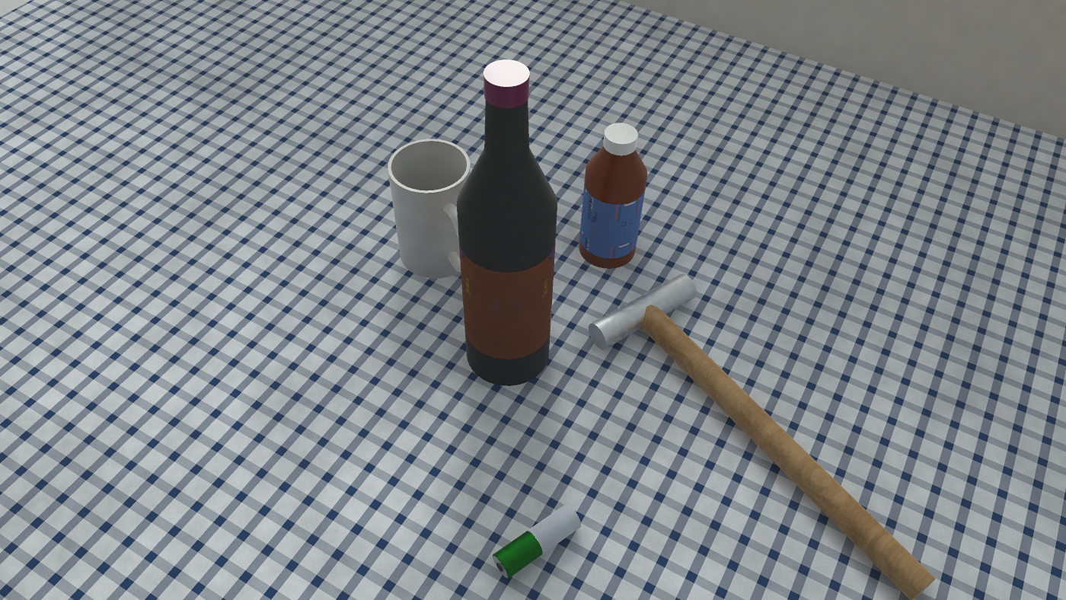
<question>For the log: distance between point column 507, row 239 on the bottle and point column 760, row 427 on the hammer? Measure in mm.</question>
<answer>Around 271 mm.</answer>
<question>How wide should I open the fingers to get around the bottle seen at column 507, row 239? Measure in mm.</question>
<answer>I'd estimate 73 mm.</answer>
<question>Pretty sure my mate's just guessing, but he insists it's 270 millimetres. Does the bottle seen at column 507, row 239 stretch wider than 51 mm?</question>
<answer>yes</answer>
